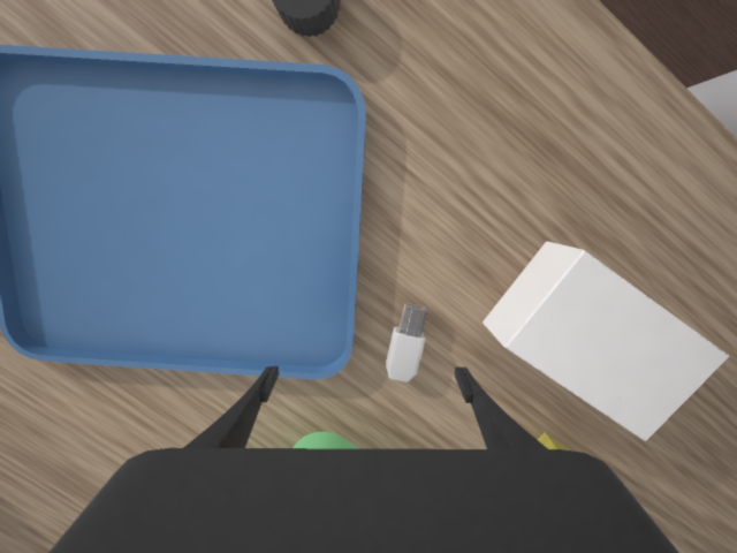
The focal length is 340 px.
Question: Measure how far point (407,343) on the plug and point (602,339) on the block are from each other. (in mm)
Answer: 89

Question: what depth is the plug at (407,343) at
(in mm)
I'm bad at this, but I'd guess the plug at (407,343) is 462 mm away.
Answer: 180

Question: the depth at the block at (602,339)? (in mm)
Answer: 154

